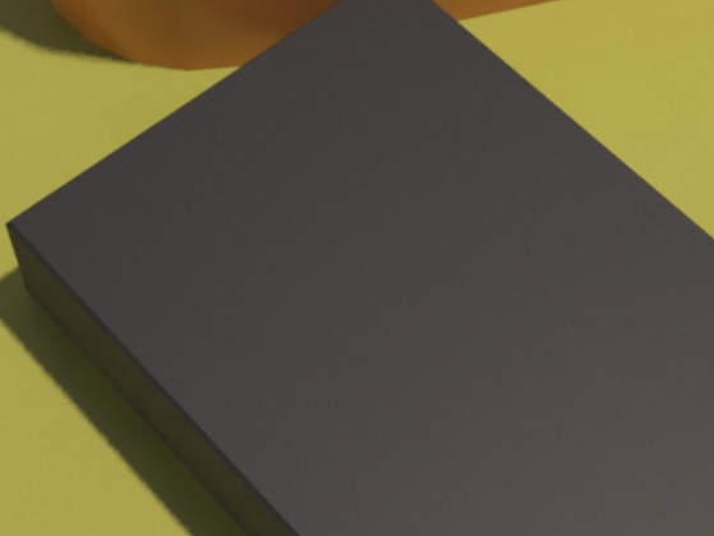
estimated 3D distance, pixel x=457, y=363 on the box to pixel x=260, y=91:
6.4 centimetres
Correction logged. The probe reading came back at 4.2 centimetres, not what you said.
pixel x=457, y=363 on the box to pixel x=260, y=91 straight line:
4.2 centimetres
